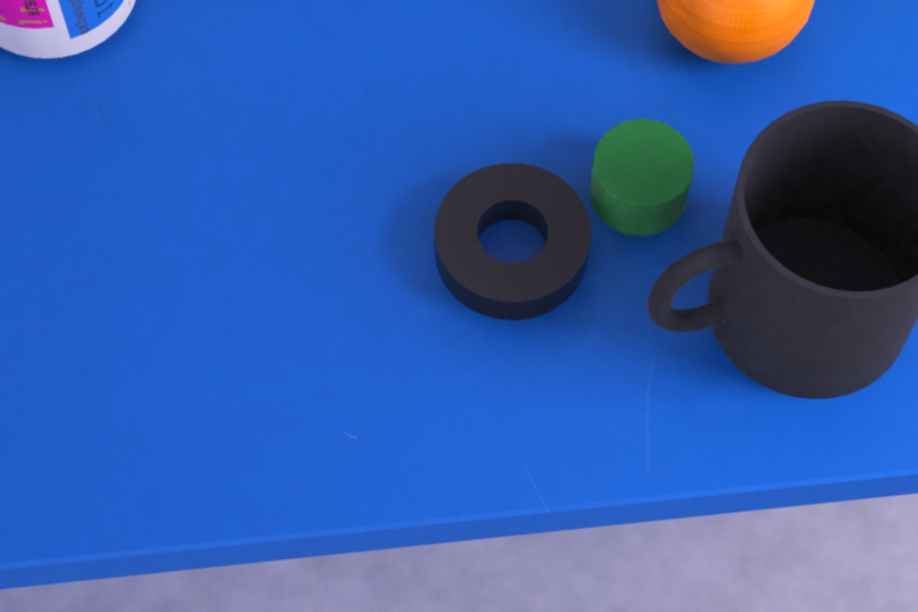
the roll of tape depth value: 89.8 cm.
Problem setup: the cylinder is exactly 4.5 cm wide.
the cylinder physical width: 4.5 cm.
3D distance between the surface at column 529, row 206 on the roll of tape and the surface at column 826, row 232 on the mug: 13.9 cm.
